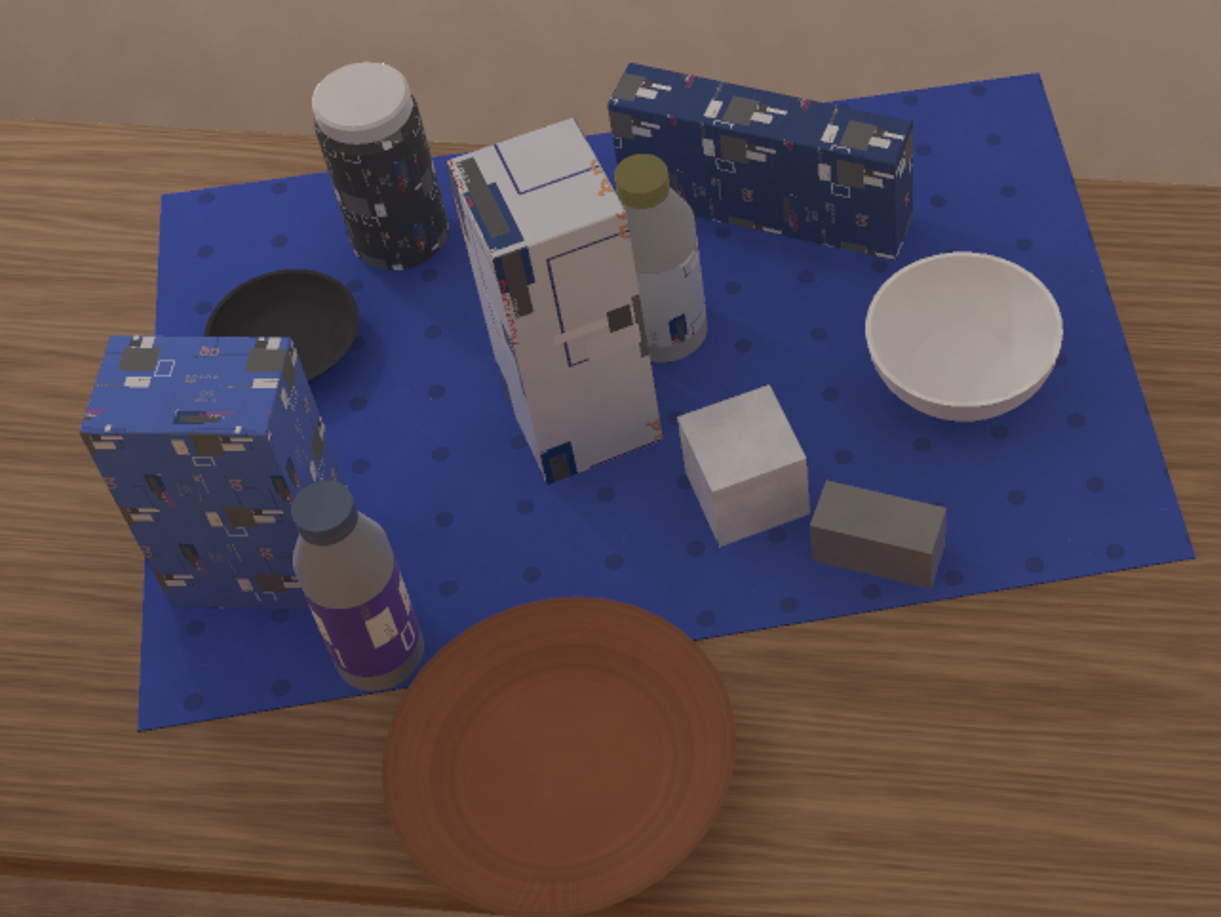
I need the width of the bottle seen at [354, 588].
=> 46 mm
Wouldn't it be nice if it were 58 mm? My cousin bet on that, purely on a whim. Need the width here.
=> 46 mm
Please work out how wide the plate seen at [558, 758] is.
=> 181 mm
